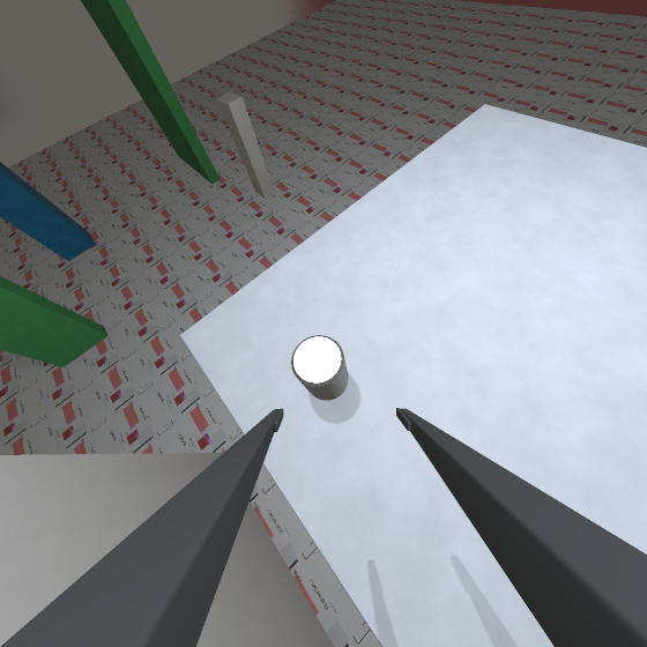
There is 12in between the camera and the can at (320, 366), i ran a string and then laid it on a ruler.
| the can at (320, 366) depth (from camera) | 12in |
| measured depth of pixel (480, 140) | 24.1in |
